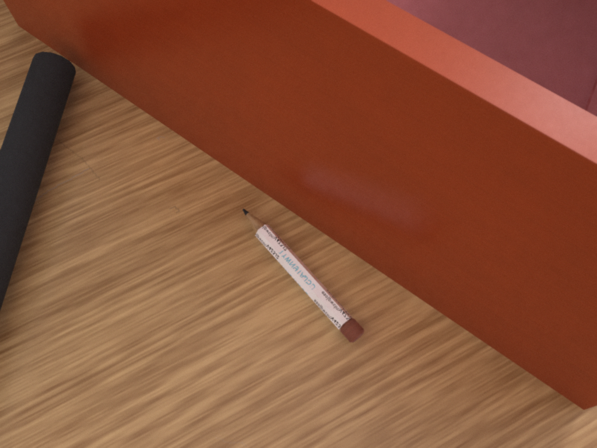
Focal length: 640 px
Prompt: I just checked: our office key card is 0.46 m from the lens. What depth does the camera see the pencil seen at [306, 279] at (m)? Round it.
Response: About 0.33 m.

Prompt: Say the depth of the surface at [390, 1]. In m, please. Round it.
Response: About 0.41 m.

